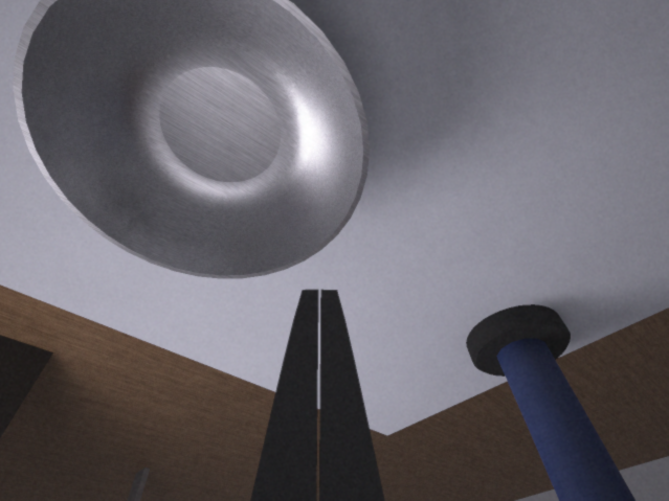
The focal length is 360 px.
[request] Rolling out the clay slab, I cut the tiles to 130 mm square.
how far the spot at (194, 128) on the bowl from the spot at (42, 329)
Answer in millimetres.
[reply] 1955
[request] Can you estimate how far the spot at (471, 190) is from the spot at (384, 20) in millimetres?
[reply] 120
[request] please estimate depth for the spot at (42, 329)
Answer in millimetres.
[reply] 1641
